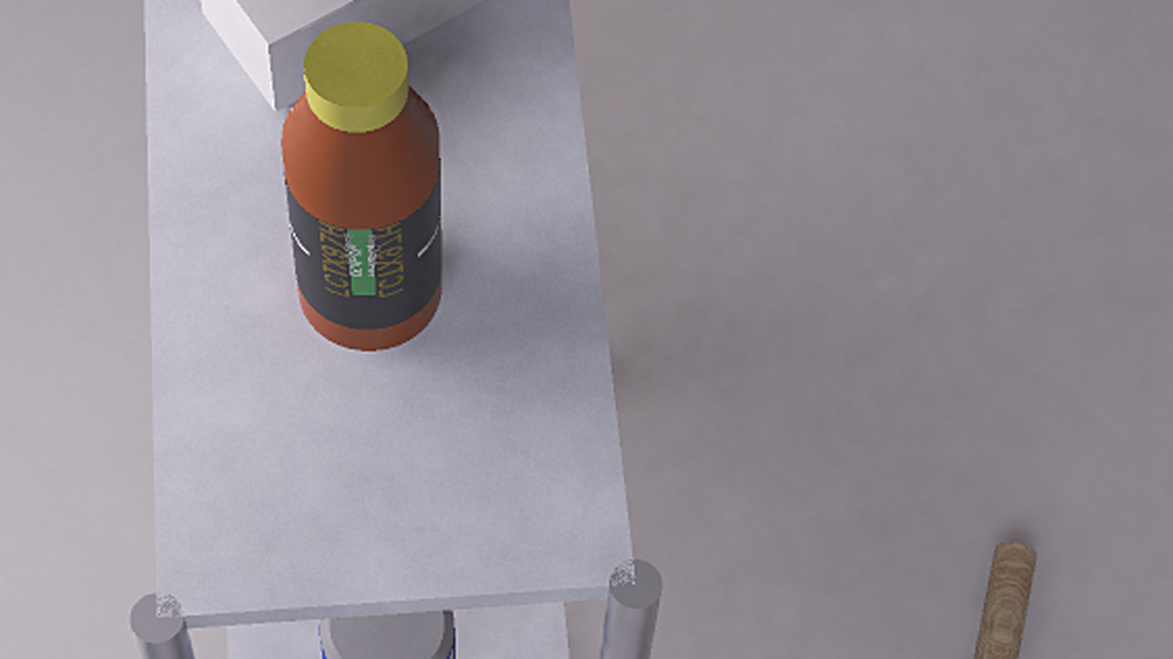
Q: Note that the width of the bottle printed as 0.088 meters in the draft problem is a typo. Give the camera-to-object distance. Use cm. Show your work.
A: Actual size ≈ 4.7 cm
Edge pixels: (285, 186), (439, 186)
Size in the image = 439 − 285 = 154 px
Focal length ≈ 2570 px
Depth = focal length × actual size / size in the image = 2570 × 4.7 / 154 = 78.4 cm
